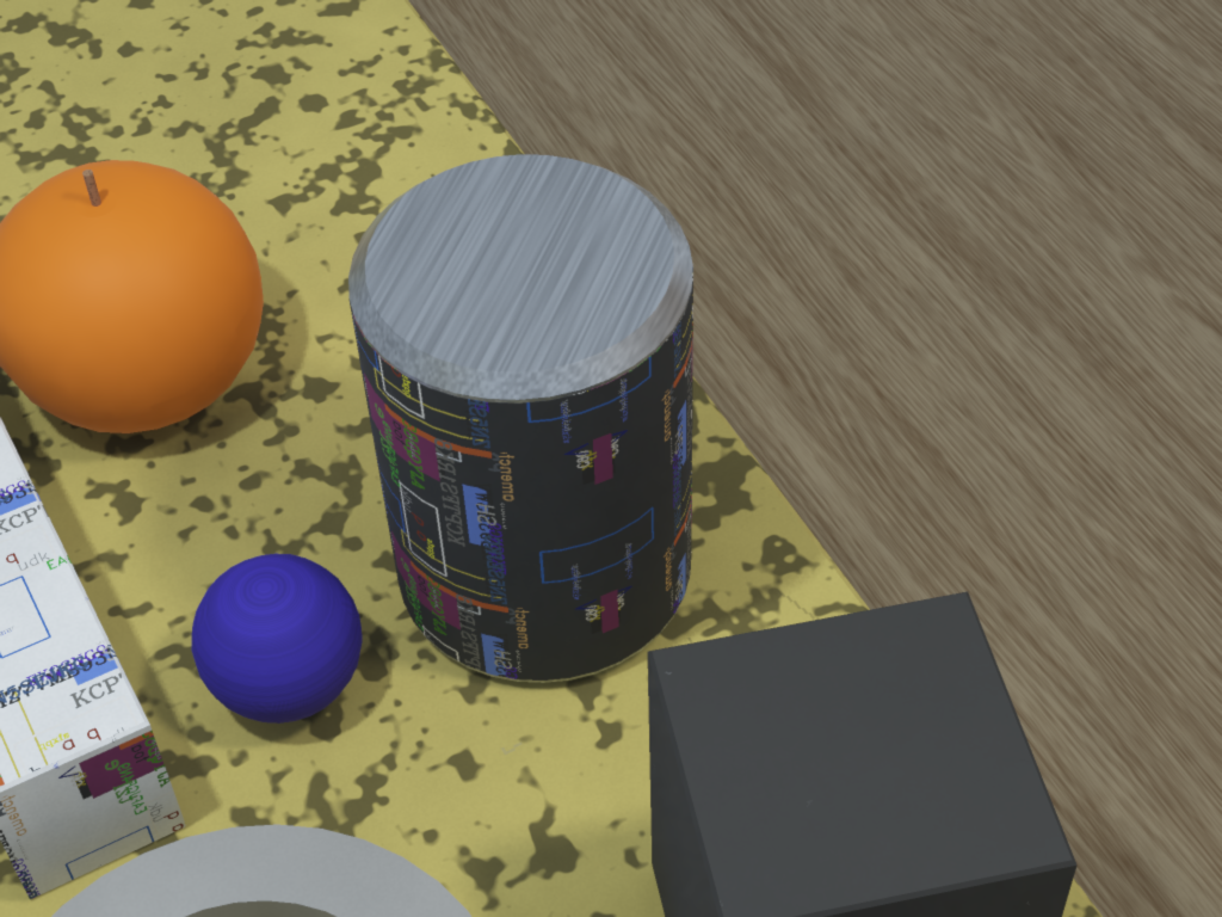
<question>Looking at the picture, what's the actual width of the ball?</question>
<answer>3.9 cm</answer>
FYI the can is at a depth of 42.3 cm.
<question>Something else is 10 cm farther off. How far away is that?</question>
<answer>52.3 cm</answer>
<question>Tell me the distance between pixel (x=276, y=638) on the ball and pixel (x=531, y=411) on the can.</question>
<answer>9.1 cm</answer>
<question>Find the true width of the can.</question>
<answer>7.1 cm</answer>
